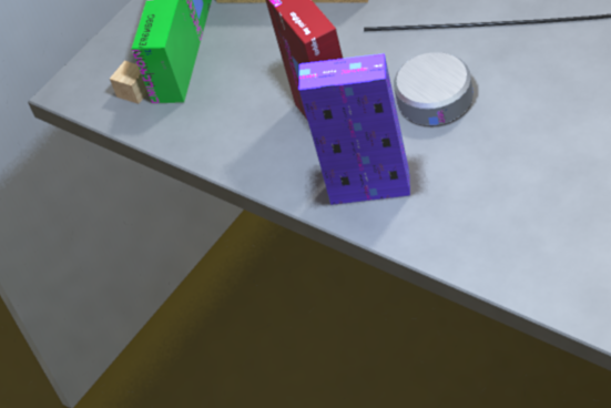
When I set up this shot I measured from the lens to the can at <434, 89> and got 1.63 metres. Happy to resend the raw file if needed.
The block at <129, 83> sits 1.73 metres from the camera.
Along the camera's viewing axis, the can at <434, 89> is 1.63 metres out.
